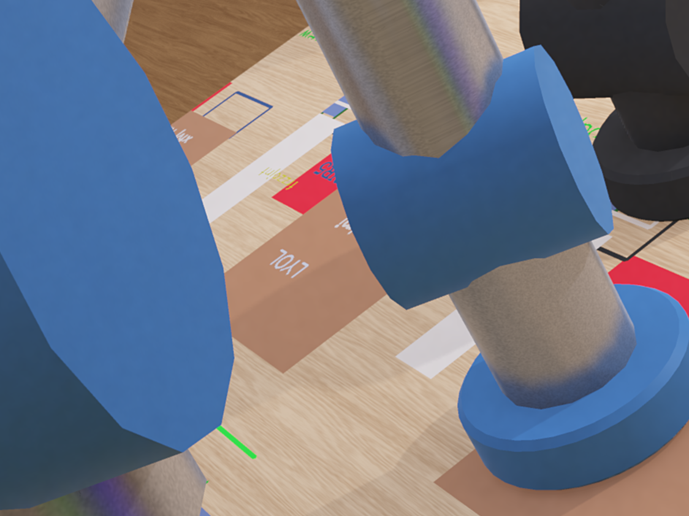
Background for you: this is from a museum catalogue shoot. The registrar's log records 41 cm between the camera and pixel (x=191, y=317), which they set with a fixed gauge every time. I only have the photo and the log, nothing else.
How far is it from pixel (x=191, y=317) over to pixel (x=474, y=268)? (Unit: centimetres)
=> 62.7
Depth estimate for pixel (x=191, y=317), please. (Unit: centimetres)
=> 41
